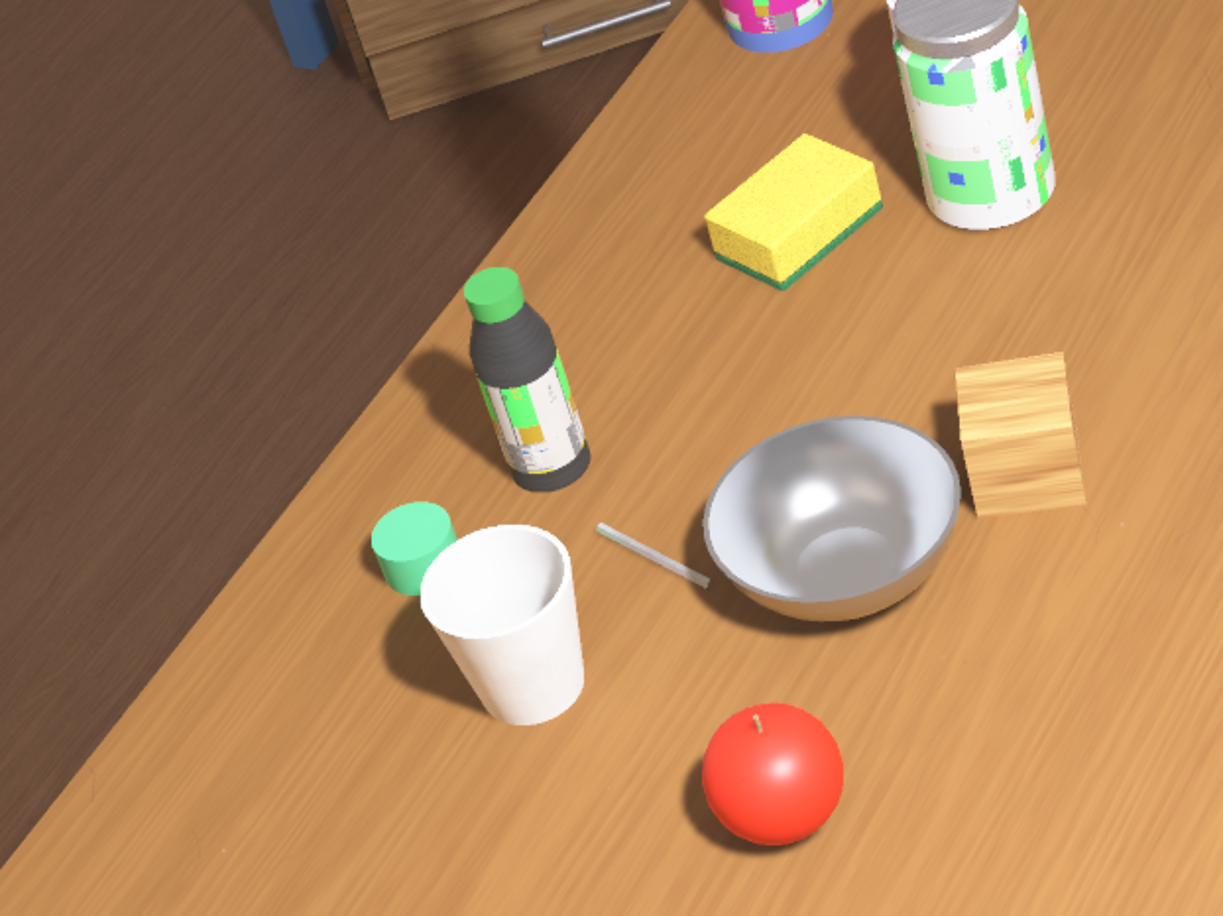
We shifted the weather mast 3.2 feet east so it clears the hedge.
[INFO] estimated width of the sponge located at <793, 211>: 0.2 feet
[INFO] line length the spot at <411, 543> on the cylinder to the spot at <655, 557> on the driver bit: 0.4 feet
